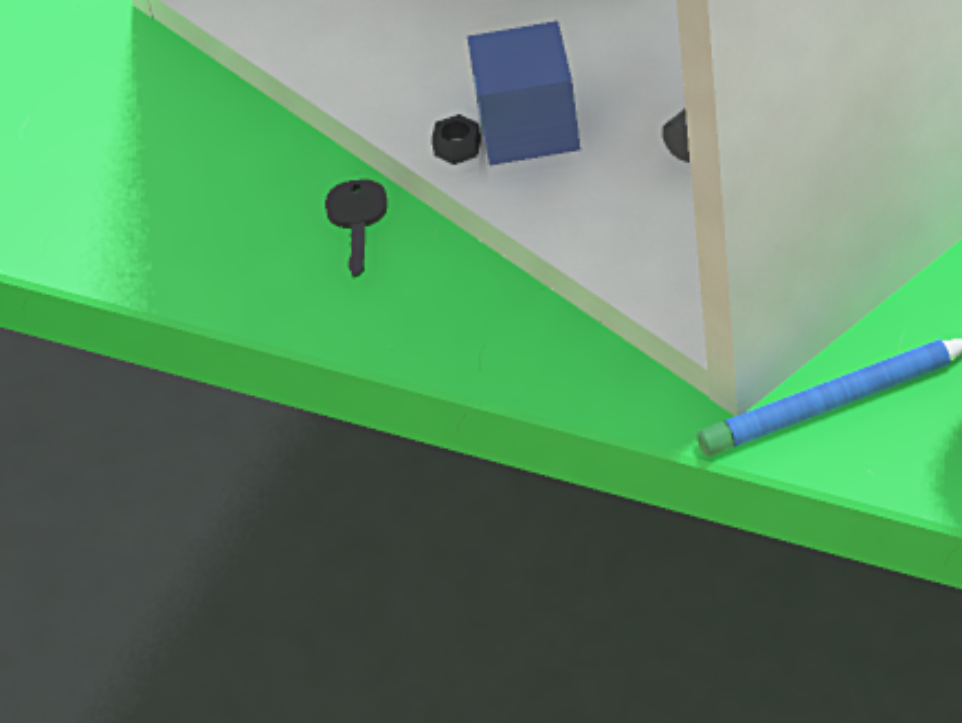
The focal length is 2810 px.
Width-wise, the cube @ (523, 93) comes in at 0.034 meters.
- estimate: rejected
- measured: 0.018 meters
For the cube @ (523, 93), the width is 0.018 meters.
